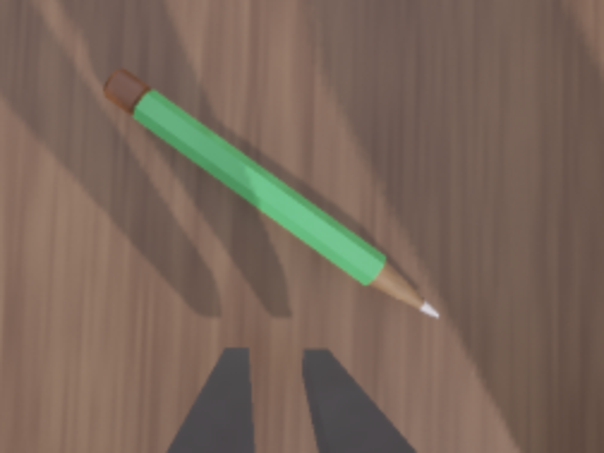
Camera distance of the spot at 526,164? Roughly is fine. 6 inches
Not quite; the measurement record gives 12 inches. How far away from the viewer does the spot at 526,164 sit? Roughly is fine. 12 inches
